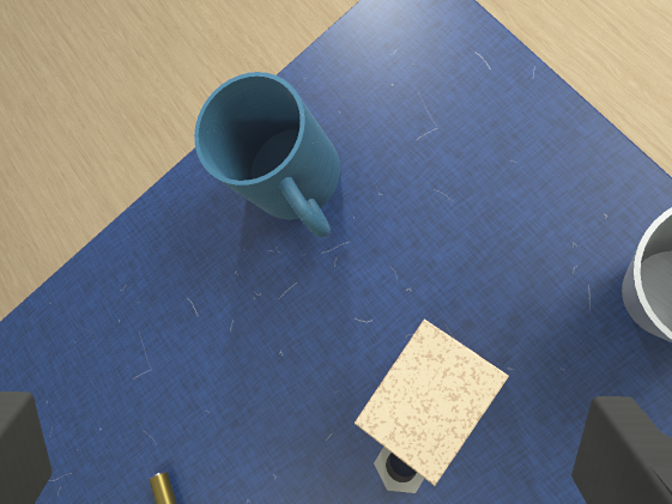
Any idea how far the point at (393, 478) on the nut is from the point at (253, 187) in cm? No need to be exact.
21 cm
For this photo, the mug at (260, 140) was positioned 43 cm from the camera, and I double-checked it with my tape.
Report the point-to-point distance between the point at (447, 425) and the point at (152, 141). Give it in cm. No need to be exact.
146 cm
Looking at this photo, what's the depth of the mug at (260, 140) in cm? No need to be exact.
43 cm
